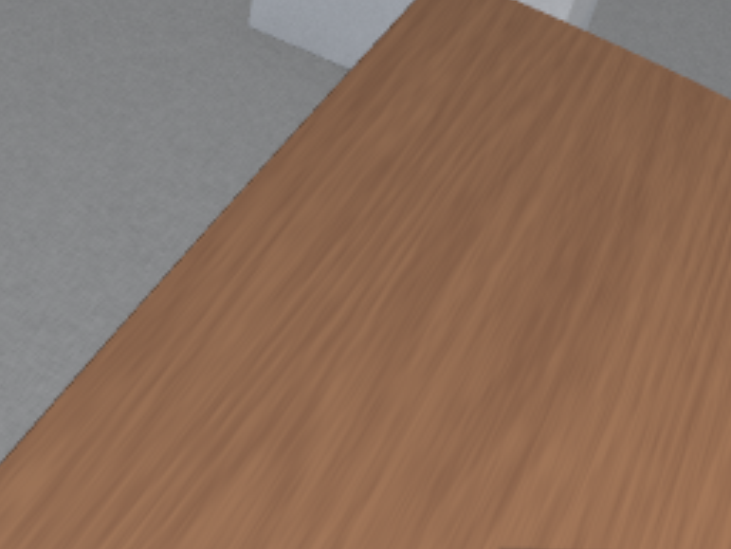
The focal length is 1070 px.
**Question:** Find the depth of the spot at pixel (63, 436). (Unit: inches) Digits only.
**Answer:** 21.2

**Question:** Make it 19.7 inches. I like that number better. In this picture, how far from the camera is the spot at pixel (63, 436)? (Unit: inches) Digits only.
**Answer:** 21.2

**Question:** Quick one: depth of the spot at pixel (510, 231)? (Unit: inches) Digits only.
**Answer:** 28.4

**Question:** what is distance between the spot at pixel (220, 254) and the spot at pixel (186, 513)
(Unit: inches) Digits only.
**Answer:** 7.2

